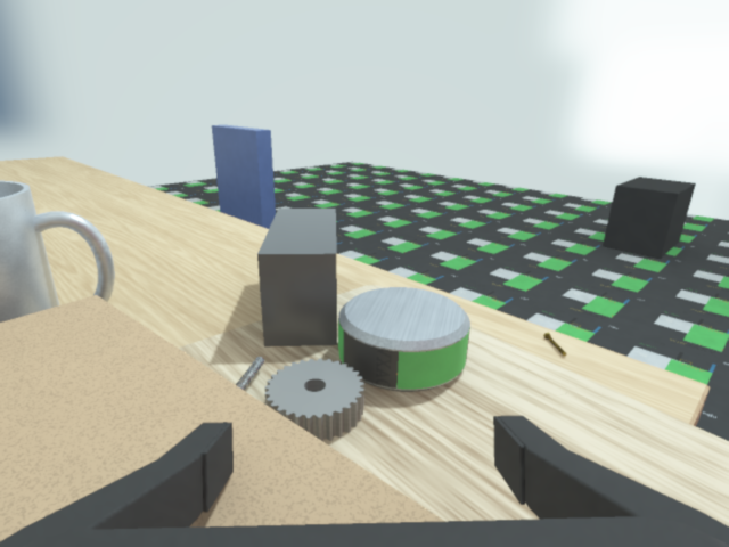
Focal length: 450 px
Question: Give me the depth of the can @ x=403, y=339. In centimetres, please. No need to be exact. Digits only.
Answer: 26

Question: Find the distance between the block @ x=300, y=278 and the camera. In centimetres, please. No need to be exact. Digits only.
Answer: 30

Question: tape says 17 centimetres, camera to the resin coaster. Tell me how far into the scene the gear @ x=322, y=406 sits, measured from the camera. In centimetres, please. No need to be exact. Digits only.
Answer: 23

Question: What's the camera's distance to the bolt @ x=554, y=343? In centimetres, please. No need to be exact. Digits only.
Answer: 32

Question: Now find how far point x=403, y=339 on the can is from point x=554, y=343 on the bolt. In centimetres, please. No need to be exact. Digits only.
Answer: 13

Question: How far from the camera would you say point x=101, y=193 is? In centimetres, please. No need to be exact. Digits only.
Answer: 78

